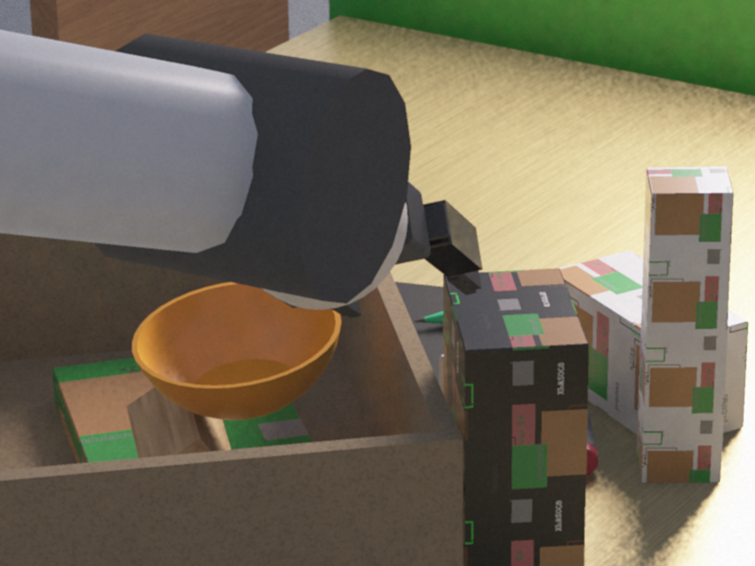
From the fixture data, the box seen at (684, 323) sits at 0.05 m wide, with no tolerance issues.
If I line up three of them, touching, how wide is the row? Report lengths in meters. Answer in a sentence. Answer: It works out to 0.15 m.
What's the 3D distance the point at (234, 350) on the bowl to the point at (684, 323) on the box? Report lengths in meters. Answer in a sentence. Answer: Measured point to point, the point at (234, 350) on the bowl and the point at (684, 323) on the box are 0.27 m apart.
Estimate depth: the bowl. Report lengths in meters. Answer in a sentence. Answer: Measured from the camera, the bowl is 1.62 m away.
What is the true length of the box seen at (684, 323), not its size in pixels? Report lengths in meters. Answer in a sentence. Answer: The longest visible dimension of the box seen at (684, 323) is 0.19 m.
